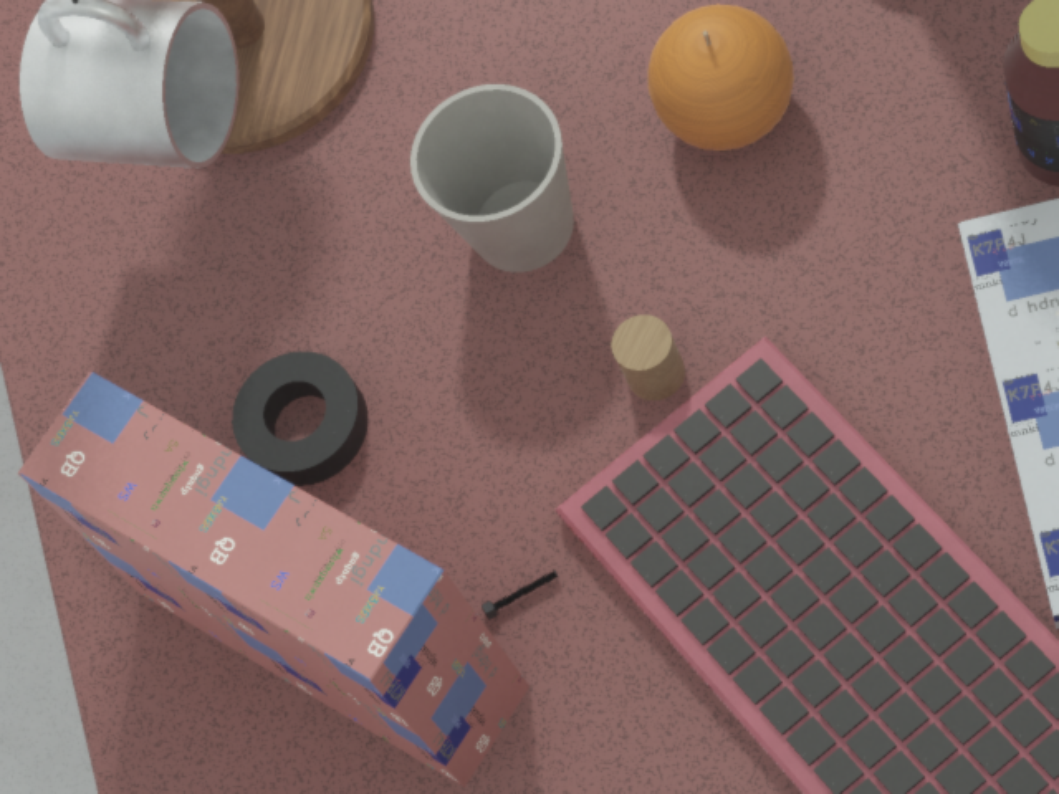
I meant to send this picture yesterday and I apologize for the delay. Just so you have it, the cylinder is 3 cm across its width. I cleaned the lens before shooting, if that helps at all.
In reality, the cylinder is 3 cm wide.
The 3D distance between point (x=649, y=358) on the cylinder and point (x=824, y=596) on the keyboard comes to 16 cm.
